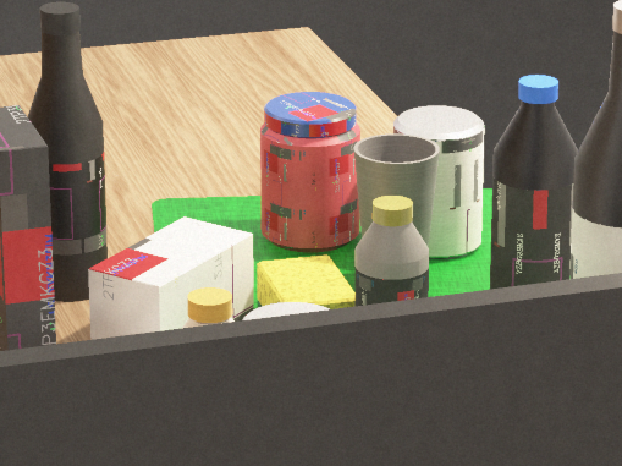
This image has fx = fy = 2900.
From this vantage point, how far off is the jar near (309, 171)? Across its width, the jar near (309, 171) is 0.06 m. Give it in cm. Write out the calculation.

Physical span ≈ 6.0 cm (as stated)
Opposite edges: (260, 171), (354, 171)
Apparent span = 354 - 260 = 94 px
Distance = focal length × physical span / apparent span = 2900 × 6.0 / 94 = 185.1 cm
